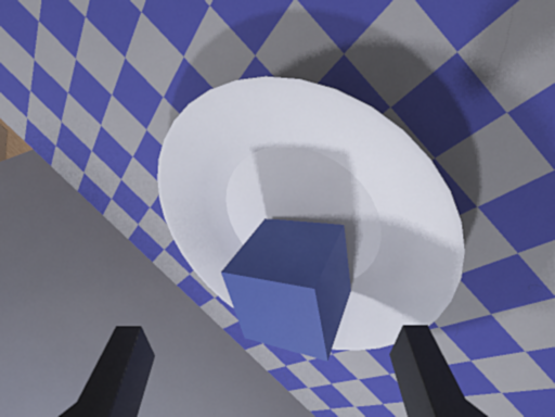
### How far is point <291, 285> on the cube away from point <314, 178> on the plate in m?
Looks like 0.064 m.

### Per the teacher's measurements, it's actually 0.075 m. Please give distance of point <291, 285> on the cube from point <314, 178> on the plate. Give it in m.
0.075 m

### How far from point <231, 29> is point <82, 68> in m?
It comes to 0.148 m.

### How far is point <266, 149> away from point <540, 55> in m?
I get 0.15 m.

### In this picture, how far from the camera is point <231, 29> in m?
That's 0.192 m.

